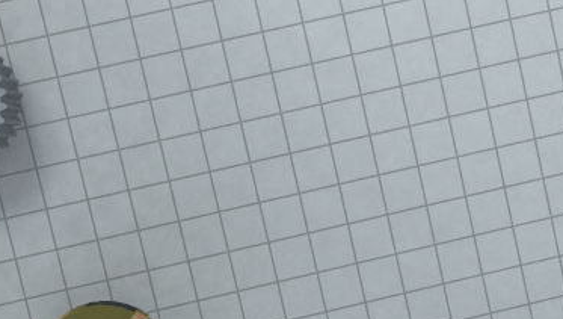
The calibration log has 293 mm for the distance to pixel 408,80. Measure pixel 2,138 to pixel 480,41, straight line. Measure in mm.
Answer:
177
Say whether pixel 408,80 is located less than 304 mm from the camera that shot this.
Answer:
Yes
